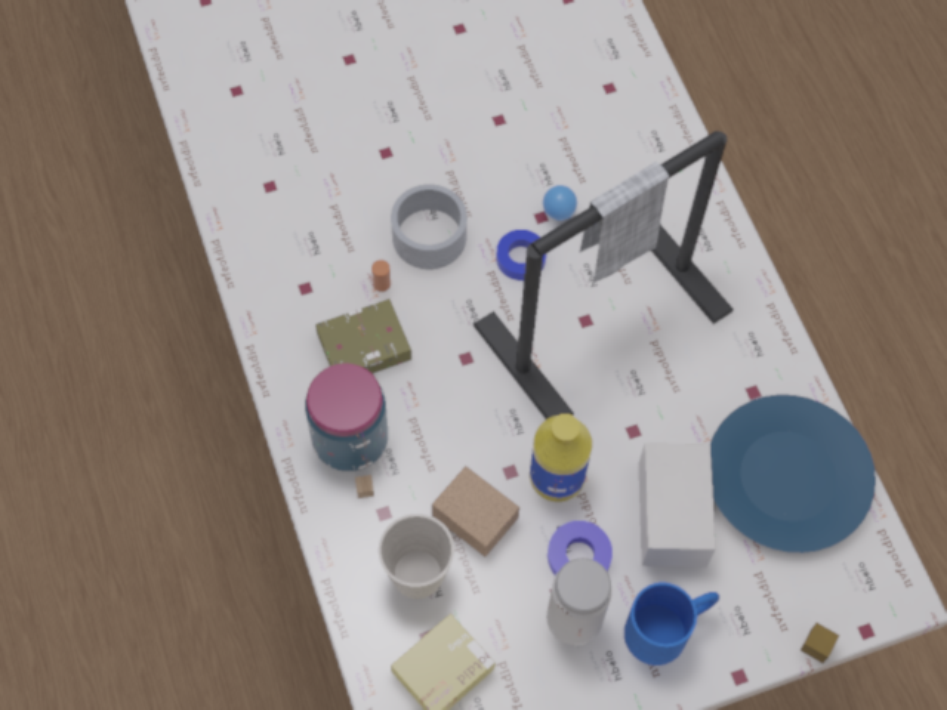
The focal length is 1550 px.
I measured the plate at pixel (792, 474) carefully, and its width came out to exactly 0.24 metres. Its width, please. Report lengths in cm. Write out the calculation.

True size ≈ 24.0 cm (as stated)
No estimate is needed, so the answer is 24.0 cm.
